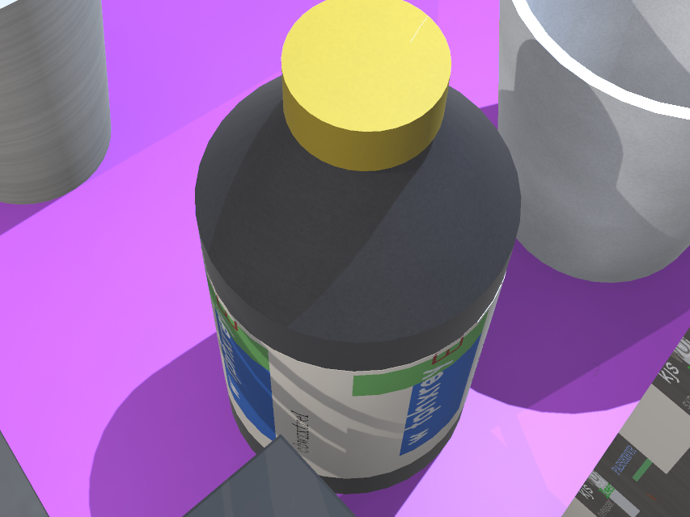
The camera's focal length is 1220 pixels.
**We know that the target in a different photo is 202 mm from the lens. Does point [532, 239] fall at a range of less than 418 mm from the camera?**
Yes

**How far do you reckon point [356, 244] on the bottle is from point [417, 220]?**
13 mm

